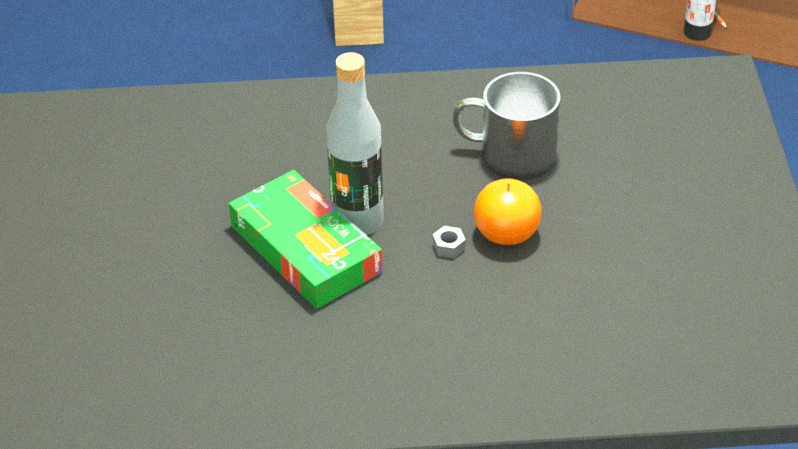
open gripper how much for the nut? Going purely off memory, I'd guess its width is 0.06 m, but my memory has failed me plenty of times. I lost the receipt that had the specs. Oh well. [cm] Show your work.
Distance from the camera ≈ 192.0 cm
Endpoints: (433, 242), (464, 242)
Size in the image = 464 − 433 = 31 px
Focal length ≈ 1710 px
Actual size = distance from the camera × size in the image / focal length = 192.0 × 31 / 1710 = 3.5 cm
